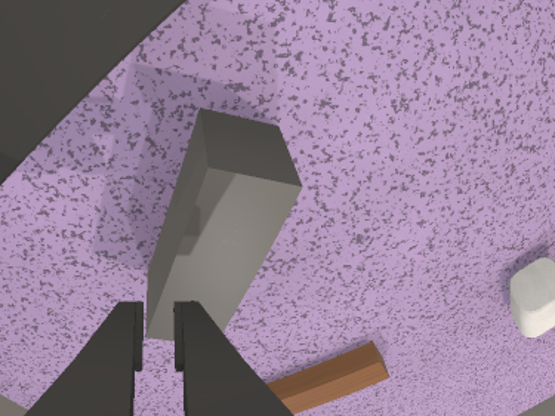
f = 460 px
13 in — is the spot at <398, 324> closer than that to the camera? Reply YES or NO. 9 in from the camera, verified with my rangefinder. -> YES
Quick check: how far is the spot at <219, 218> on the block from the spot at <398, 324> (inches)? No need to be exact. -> 6
